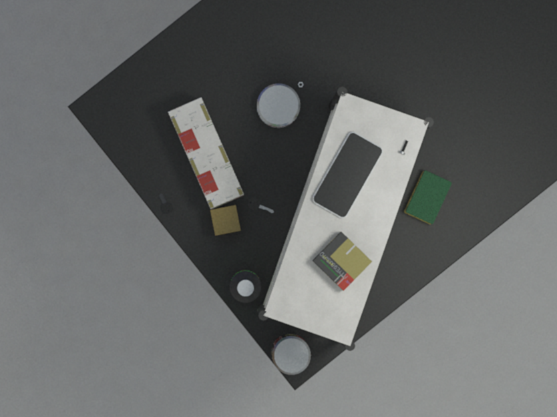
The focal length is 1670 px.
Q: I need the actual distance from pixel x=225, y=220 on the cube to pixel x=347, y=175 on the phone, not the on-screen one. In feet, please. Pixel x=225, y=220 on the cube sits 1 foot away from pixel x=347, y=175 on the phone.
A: 1 foot
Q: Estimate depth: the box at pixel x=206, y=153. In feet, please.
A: 9.1 feet
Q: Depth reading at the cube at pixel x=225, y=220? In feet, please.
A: 9.2 feet
